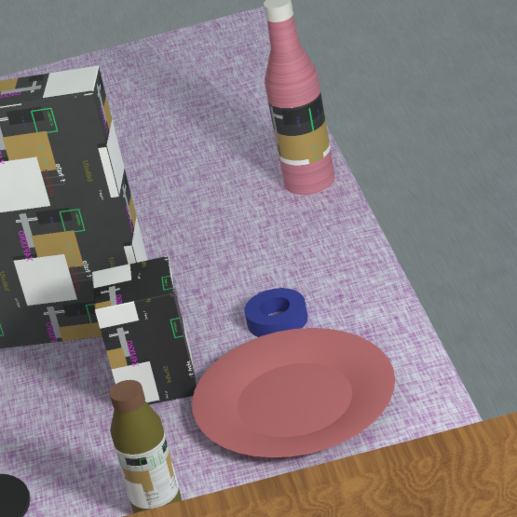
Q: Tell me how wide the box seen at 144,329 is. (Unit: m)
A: About 0.08m.
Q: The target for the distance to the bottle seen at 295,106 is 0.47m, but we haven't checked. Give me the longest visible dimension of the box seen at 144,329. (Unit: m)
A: About 0.14m.
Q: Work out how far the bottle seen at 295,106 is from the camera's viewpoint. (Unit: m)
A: About 1.93m.
